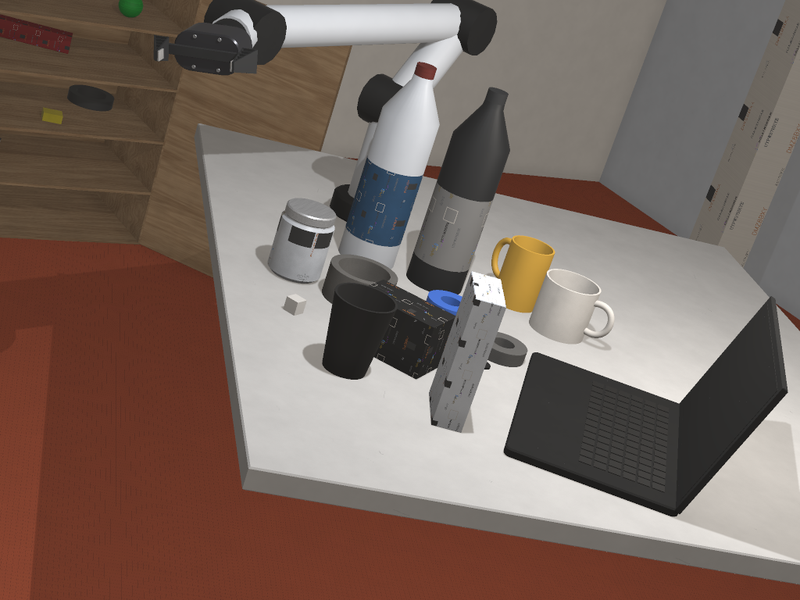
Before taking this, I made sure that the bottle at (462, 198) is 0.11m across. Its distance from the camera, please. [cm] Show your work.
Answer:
Actual size = 11.0 cm, as given
Opposite edges: (436, 181), (492, 199)
Apparent size = sqrt((492 - 436)^2 + (199 - 181)^2) = 59 px
Focal length ≈ 1520 px
Distance = focal length * actual size / apparent size = 1520 * 11.0 / 59 = 283.4 cm
